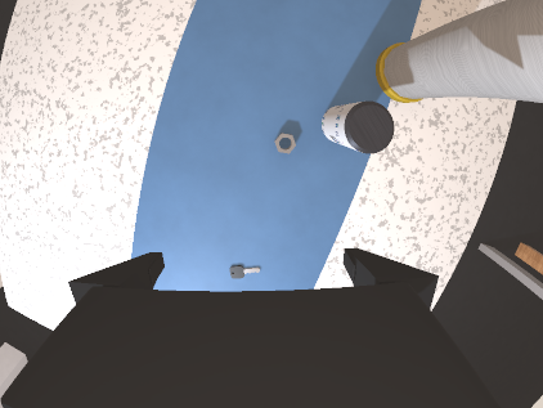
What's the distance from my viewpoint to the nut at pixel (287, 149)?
388 millimeters
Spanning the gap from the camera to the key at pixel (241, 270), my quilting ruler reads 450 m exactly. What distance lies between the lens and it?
About 452 millimeters, going by the photo. Is 450 m a typo?
